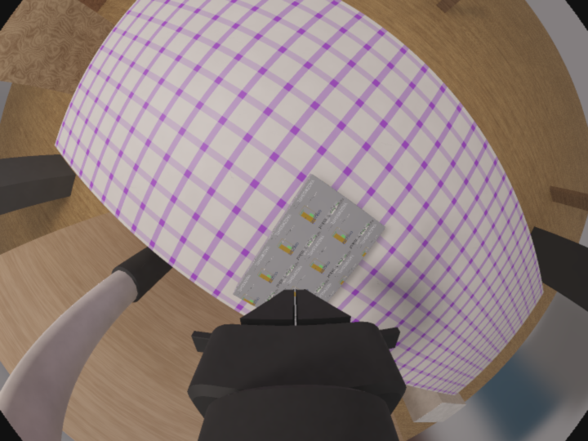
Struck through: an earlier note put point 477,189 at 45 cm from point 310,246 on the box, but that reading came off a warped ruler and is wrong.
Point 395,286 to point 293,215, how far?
roughly 25.5 cm
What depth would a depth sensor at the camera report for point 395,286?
roughly 38.7 cm
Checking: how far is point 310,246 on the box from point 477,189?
roughly 37.9 cm
